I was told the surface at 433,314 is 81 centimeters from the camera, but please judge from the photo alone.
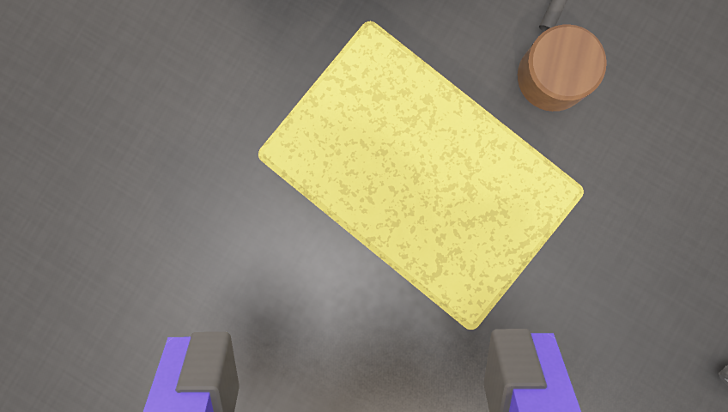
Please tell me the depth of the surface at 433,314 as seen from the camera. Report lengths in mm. 235 mm.
